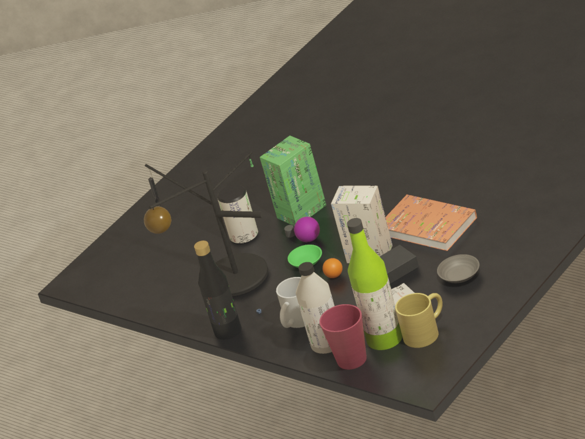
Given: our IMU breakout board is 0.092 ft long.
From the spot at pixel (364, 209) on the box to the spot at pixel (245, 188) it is 1 ft.
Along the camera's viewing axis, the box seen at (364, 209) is 16 ft out.
